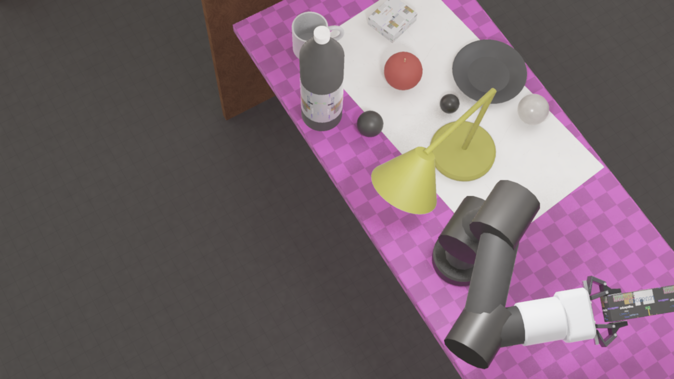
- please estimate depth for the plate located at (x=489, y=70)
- 2.15 m
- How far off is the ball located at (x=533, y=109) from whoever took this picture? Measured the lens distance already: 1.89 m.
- 1.89 m
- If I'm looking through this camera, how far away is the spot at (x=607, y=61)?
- 2.71 m
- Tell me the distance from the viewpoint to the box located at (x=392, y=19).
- 2.01 m
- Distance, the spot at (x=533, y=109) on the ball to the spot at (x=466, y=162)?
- 0.17 m
